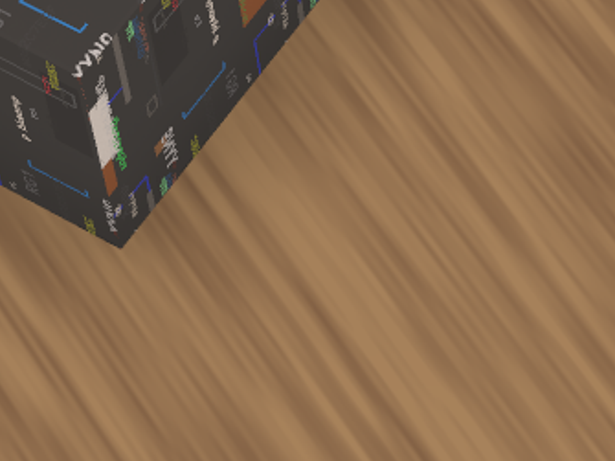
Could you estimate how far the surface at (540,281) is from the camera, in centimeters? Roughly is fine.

102

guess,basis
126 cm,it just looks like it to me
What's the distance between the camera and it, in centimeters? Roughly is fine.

102

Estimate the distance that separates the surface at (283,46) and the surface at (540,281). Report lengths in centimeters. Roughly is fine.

10

